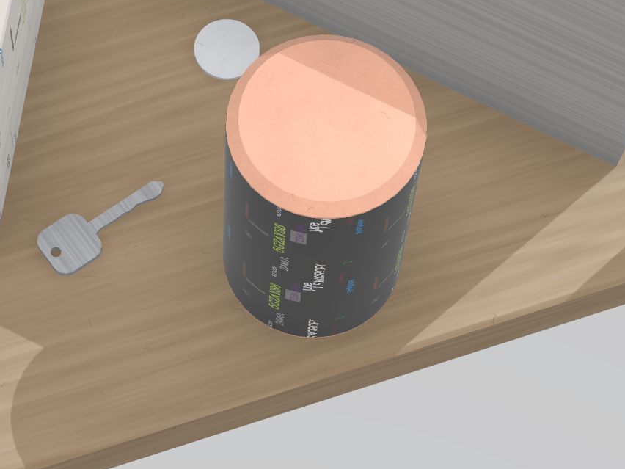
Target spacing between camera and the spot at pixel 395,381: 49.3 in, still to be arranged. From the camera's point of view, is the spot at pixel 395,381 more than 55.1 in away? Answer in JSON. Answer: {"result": true}
